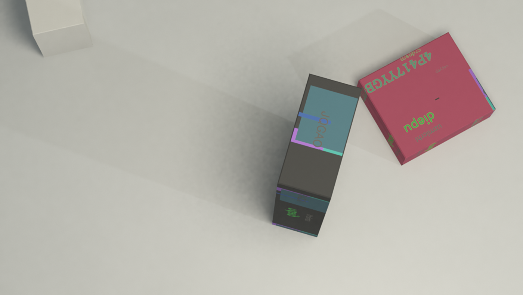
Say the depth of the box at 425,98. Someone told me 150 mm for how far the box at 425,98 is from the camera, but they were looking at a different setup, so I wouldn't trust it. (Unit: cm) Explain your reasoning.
Actual size ≈ 9.2 cm
Opposite edges: (377, 124), (473, 71)
Size in the image = √((473 - 377)² + (124 - 71)²) = 110 px
Focal length ≈ 1250 px
Depth = focal length × actual size / size in the image = 1250 × 9.2 / 110 = 104.5 cm
